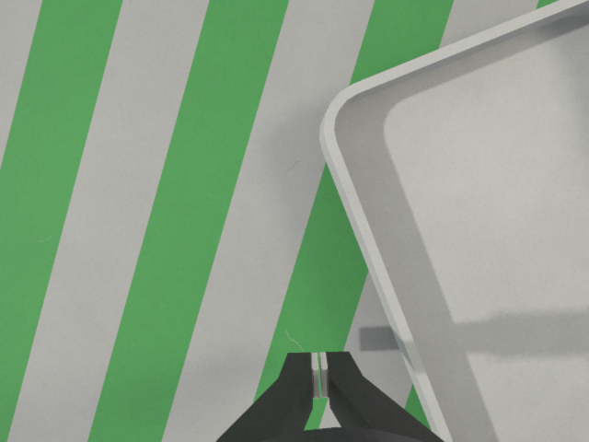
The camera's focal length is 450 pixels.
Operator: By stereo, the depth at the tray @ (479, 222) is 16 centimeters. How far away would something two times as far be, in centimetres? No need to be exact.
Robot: 32 centimeters
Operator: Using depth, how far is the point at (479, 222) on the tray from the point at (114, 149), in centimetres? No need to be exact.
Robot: 13 centimeters
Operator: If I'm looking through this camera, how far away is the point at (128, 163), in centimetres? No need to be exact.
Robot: 16 centimeters
